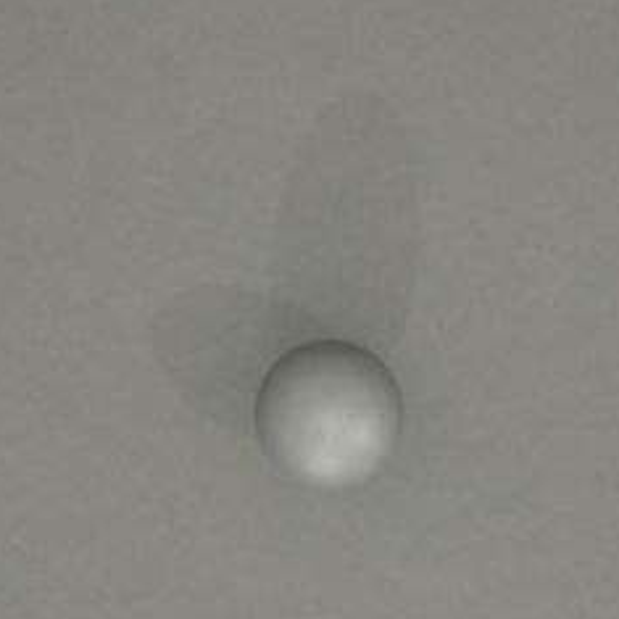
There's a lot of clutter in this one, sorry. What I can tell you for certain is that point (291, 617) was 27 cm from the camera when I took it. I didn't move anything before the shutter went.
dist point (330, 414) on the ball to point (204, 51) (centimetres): 9.6
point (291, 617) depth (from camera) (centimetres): 27
